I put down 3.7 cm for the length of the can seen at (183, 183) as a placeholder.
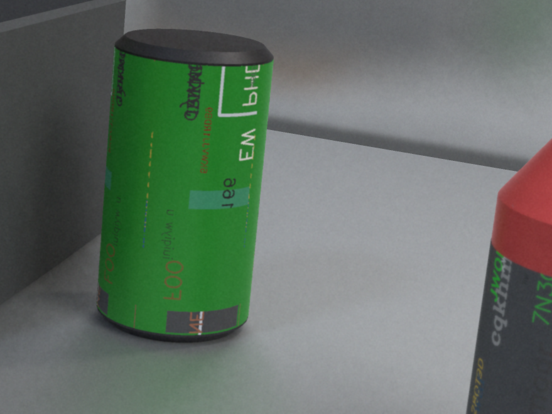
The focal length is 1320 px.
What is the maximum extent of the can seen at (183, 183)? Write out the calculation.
Depth ≈ 54.7 cm
Endpoints: (166, 341), (196, 30)
Apparent size = √((196 - 166)² + (341 - 30)²) = 312 px
True size = depth × apparent size / focal length = 54.7 × 312 / 1320 = 12.9 cm
